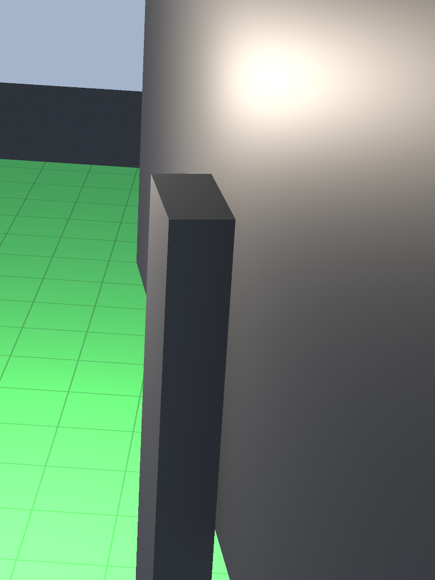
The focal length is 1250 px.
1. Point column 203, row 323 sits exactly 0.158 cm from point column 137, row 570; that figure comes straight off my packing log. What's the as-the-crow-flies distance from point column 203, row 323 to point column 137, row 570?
About 0.158 m, going by the photo. Is 0.158 cm a typo?
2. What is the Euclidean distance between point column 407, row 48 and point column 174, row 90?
0.359 m.
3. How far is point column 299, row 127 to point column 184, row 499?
0.195 m.
